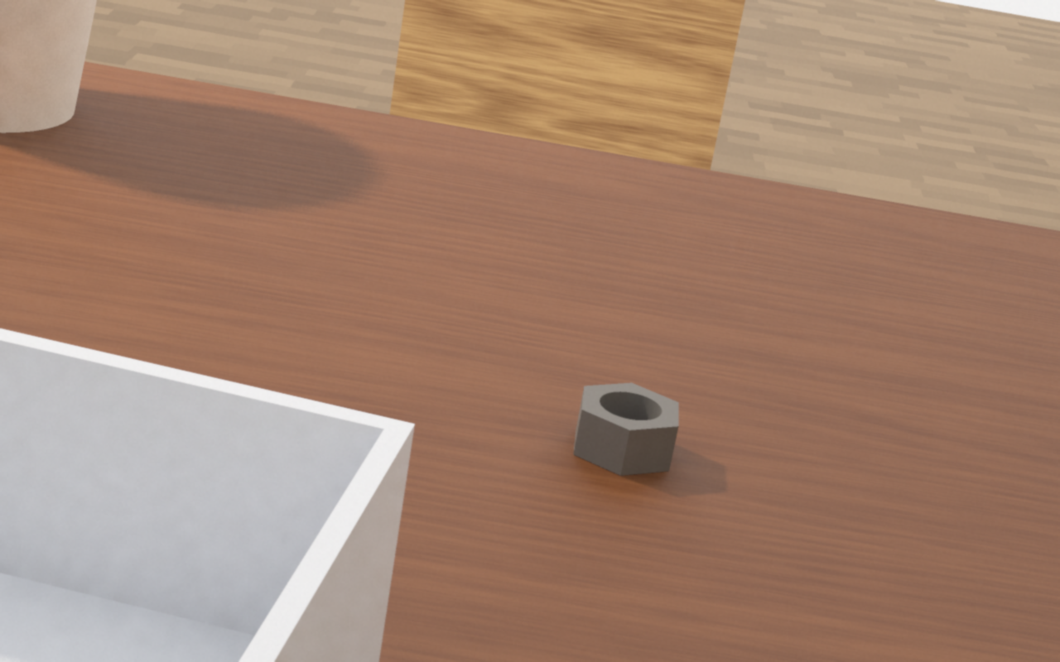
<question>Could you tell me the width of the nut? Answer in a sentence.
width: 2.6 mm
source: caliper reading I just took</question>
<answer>Roughly 2.6cm. The 2.6 mm figure must have the wrong number or unit.</answer>
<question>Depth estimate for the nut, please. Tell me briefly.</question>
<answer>Somewhere near 49.1cm.</answer>
